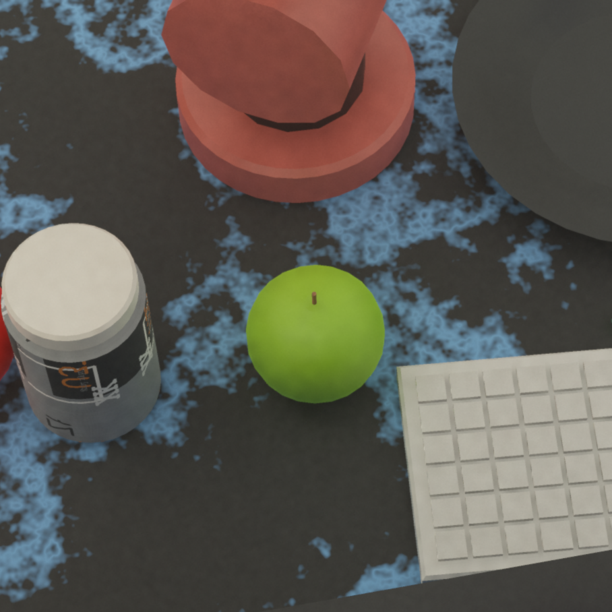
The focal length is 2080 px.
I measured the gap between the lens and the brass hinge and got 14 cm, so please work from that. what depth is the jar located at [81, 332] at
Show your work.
Actual size ≈ 7.5 cm
Endpoints: (13, 351), (150, 314)
Size in the image = √((150 - 13)² + (351 - 314)²) = 142 px
Distance from the camera = focal length × actual size / size in the image = 2080 × 7.5 / 142 = 109.9 cm
